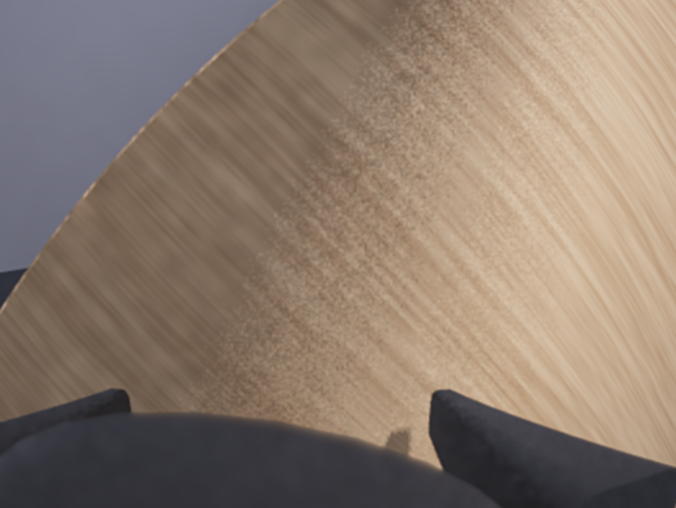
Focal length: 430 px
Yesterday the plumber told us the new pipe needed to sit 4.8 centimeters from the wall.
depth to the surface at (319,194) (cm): 12.5
